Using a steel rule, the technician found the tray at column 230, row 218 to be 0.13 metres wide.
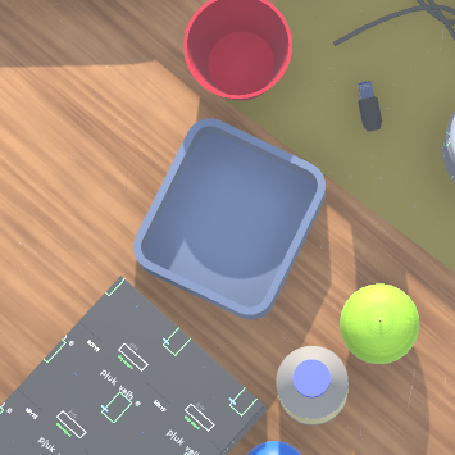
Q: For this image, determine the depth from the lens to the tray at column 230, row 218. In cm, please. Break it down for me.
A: Actual size ≈ 13.0 cm (given)
Edge pixels: (162, 185), (299, 252)
Size in pixels = sqrt((299 - 162)^2 + (252 - 185)^2) = 153 px
Focal length ≈ 2450 px
Depth = focal length * actual size / size in pixels = 2450 * 13.0 / 153 = 208.2 cm
